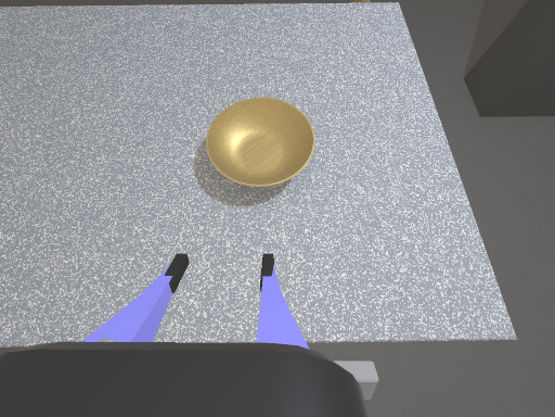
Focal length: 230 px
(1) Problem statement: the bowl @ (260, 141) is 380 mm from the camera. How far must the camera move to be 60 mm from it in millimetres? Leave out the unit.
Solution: 320
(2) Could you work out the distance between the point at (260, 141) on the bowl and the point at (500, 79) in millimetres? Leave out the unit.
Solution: 1626
